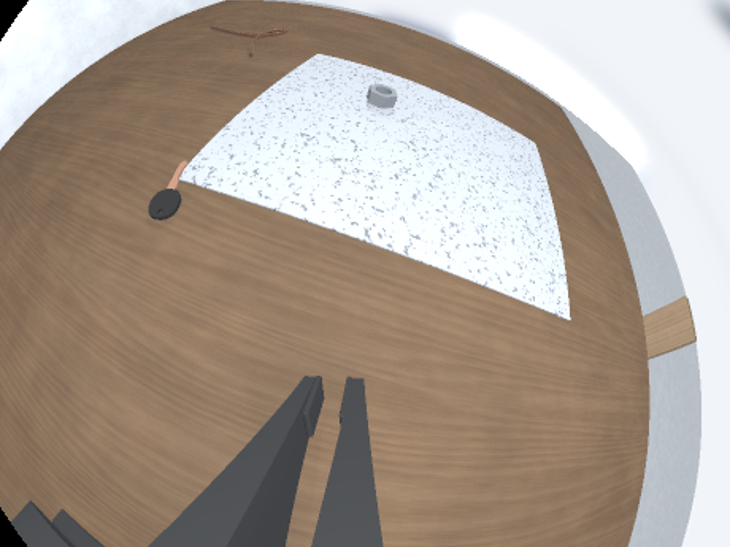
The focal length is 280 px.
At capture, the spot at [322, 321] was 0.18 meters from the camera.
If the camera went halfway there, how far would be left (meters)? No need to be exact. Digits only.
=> 0.09
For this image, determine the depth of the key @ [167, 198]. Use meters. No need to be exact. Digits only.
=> 0.18
